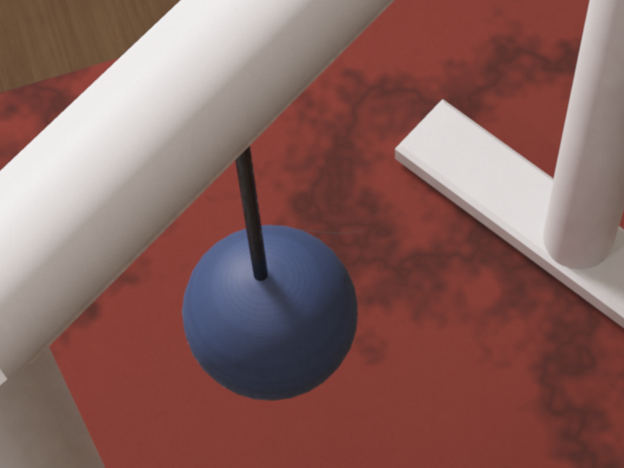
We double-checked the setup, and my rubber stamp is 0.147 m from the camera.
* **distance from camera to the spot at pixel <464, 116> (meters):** 0.682
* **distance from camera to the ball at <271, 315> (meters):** 0.391
